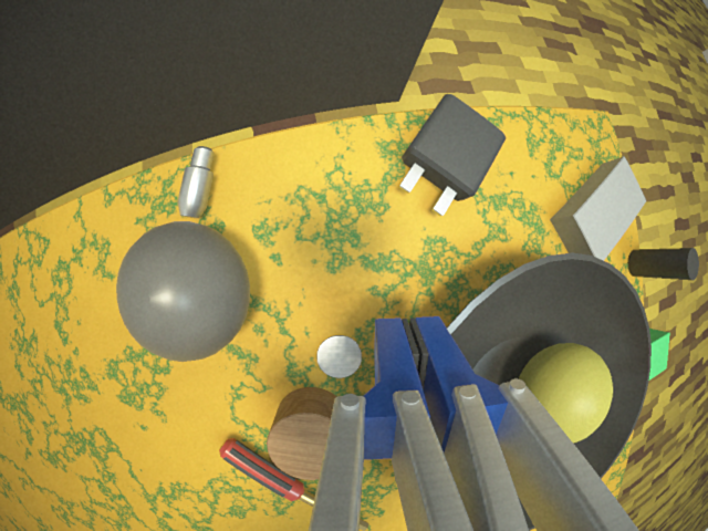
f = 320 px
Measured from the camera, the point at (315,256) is 17.7 cm away.
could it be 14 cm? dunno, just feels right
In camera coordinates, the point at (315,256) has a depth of 17.7 cm.
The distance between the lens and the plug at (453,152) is 15.7 cm.
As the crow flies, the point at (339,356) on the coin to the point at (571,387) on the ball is 12.9 cm.
